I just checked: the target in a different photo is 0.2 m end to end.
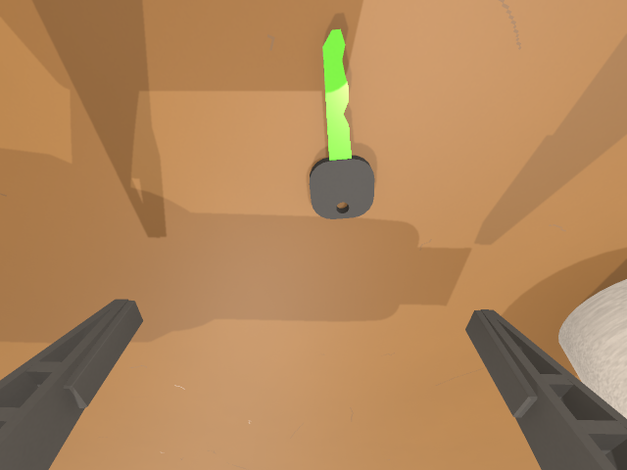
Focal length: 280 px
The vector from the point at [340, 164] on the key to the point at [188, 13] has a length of 0.05 m.
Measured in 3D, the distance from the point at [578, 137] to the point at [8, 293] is 0.208 m.
